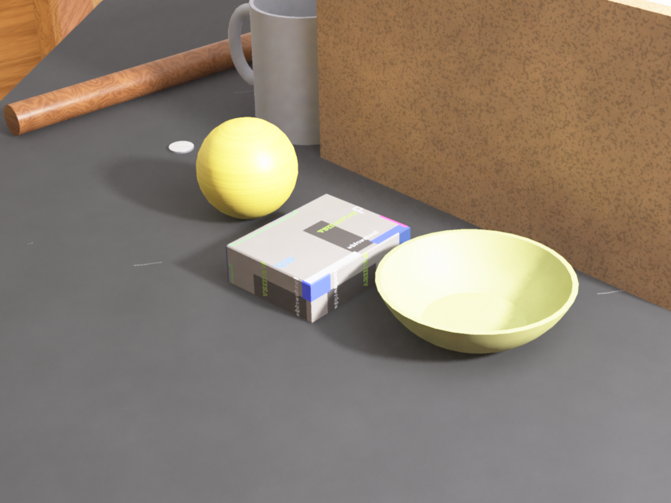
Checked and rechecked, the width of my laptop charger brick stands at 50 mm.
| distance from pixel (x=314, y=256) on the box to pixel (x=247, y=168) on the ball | 89 mm |
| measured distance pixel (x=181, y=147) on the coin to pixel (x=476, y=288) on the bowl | 290 mm |
